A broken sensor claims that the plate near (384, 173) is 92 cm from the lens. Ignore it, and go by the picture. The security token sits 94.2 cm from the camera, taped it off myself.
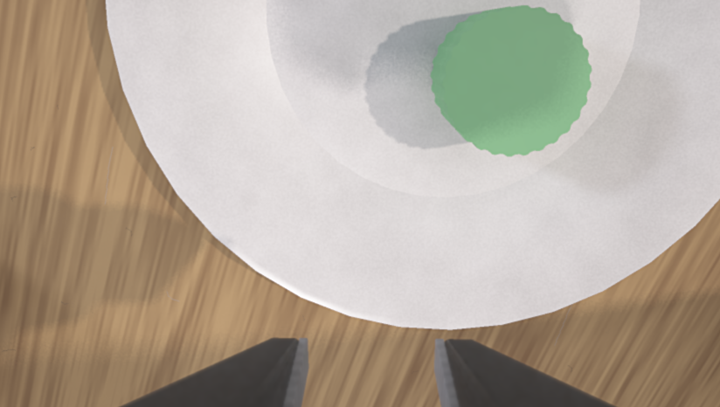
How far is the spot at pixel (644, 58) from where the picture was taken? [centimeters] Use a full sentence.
The camera is separated from the spot at pixel (644, 58) by 17.8 cm.

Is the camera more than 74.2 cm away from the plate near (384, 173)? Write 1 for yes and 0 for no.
0

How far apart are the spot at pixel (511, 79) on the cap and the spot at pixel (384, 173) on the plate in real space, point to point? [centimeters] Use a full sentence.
The 3D distance between the spot at pixel (511, 79) on the cap and the spot at pixel (384, 173) on the plate comes to 5.8 cm.

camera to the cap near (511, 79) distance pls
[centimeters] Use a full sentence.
The camera sees the cap near (511, 79) at a depth of 15.3 cm.

